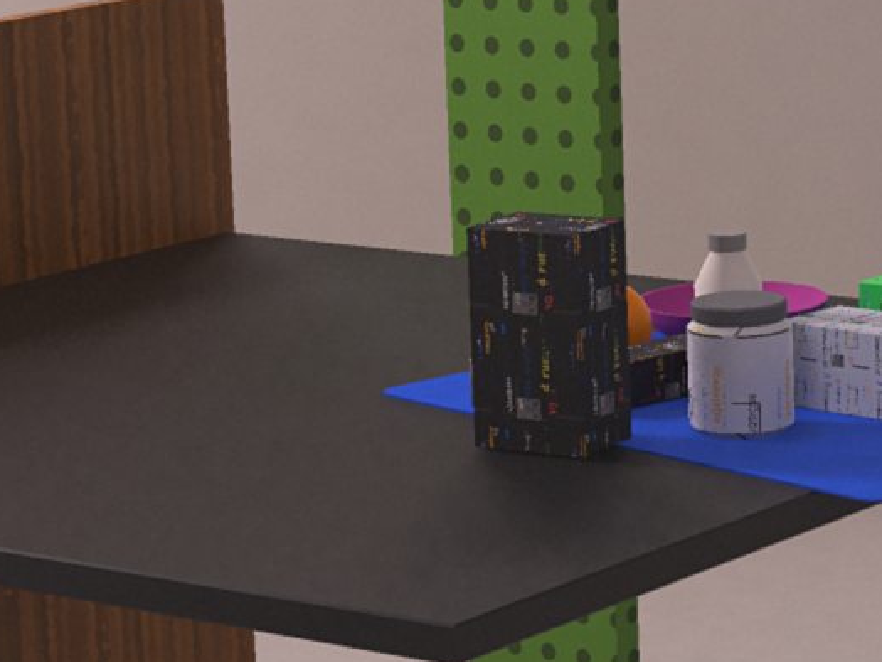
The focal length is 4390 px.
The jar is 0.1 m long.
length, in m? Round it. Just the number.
0.1
